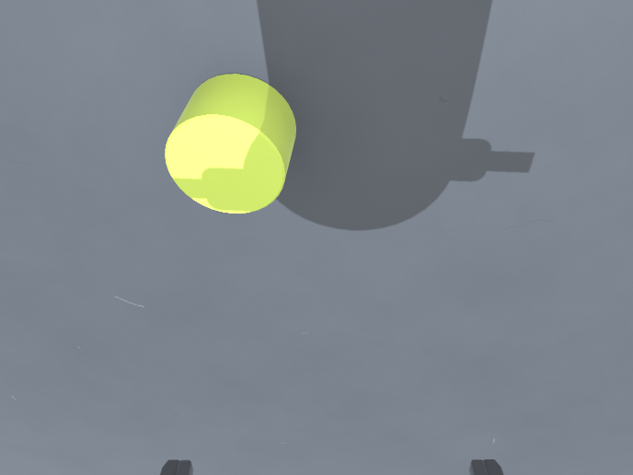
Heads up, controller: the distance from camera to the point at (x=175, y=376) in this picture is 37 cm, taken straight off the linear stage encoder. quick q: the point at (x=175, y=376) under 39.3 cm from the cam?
yep
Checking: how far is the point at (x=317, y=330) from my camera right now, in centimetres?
31.1 cm
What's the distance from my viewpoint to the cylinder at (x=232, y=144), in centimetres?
18.5 cm
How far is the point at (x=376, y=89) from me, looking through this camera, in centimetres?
19.8 cm
